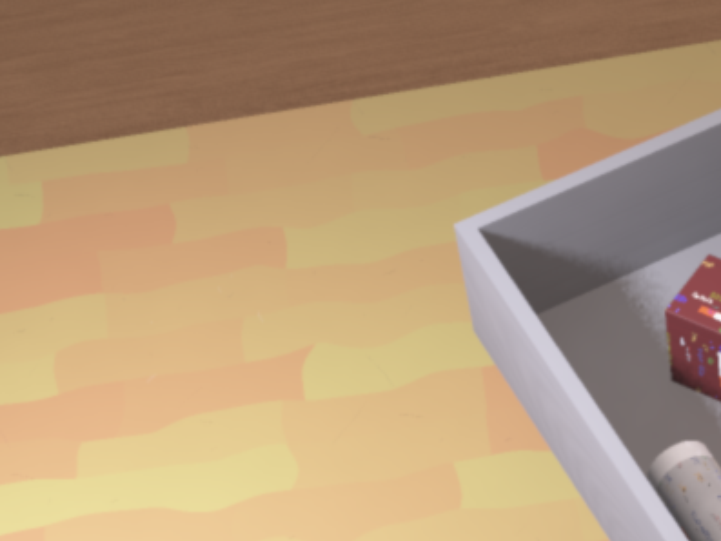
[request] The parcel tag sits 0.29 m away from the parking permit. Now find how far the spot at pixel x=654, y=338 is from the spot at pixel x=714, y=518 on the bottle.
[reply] Straight line: 0.21 m.
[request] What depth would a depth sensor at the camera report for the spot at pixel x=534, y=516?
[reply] It's 1.91 m away.
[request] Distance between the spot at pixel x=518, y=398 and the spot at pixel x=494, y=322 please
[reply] Roughly 0.07 m in a straight line.
